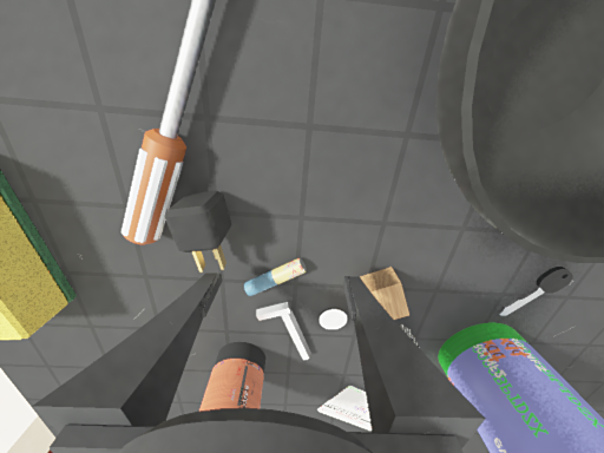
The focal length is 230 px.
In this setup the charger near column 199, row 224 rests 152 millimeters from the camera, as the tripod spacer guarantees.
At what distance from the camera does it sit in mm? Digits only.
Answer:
152
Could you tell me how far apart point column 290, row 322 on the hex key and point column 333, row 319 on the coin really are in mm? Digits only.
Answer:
45
